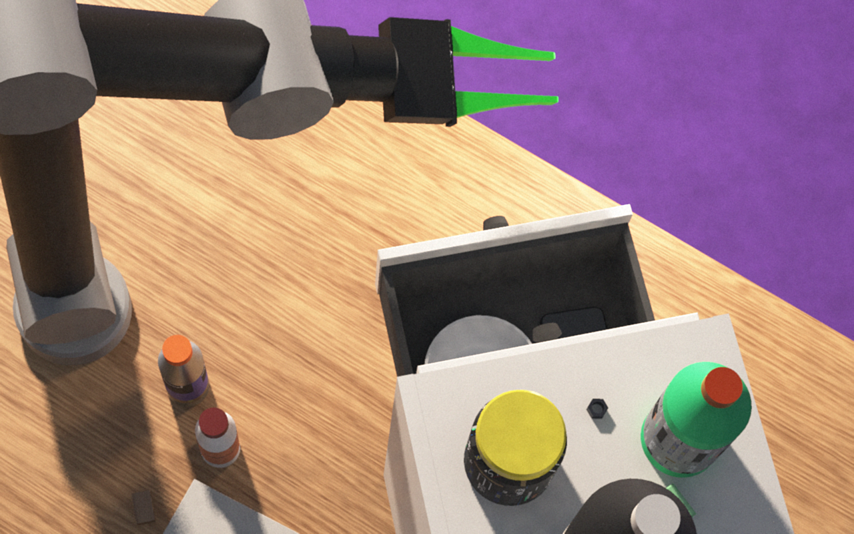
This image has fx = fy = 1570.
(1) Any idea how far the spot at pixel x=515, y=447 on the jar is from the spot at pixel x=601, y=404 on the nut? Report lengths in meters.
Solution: 0.14 m.
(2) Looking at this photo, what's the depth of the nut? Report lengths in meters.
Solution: 1.38 m.
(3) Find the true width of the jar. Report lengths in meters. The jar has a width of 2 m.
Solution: Roughly 0.08 m. The 2 m figure must have the wrong number or unit.
